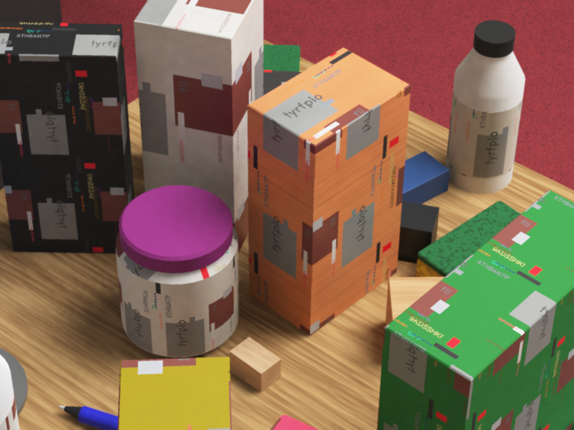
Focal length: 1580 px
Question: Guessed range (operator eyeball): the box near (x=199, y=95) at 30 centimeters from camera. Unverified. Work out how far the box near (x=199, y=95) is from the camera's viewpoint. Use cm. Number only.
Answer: 108

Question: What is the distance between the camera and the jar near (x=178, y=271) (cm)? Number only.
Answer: 104.2

